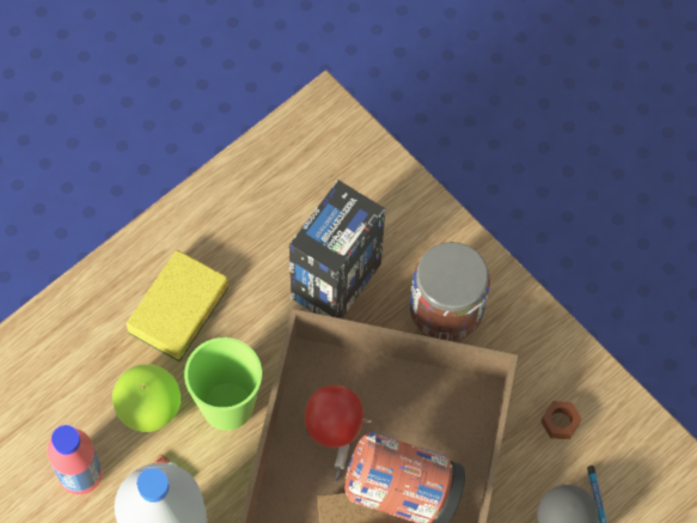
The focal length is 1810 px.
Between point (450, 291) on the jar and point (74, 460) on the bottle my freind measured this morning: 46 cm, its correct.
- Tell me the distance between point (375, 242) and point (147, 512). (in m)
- About 0.47 m
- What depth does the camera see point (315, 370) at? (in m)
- About 2.12 m
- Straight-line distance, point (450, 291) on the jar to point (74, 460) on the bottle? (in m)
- 0.46 m
